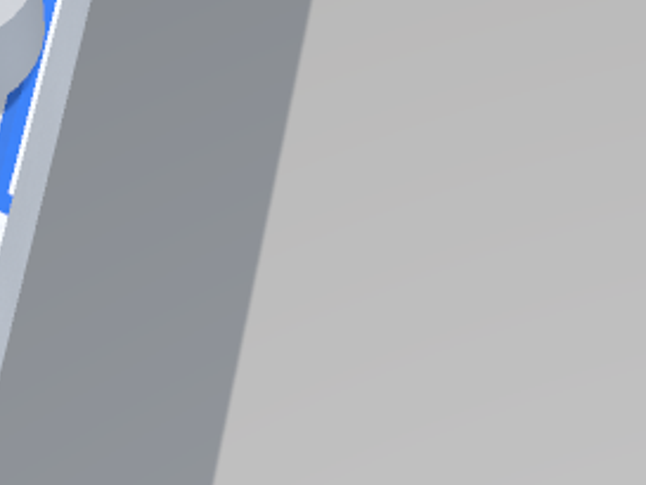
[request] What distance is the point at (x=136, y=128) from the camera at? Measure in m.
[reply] Approximately 1.3 metres
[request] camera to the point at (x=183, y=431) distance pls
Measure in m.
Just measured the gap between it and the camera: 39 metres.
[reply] I think there's been a mix-up: it looks like 1.24 metres, not 39 metres.
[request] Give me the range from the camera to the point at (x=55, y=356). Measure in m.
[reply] Approximately 1.25 metres
